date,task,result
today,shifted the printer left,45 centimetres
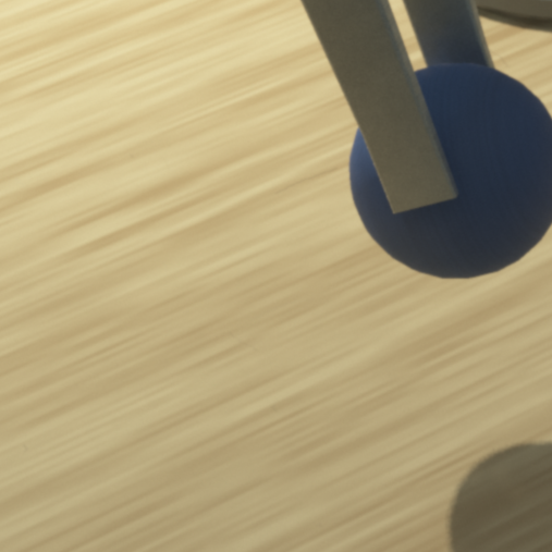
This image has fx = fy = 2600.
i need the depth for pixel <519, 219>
Roughly 77.6 centimetres.

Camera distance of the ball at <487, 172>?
Roughly 76.7 centimetres.

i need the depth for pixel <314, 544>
Roughly 79.8 centimetres.

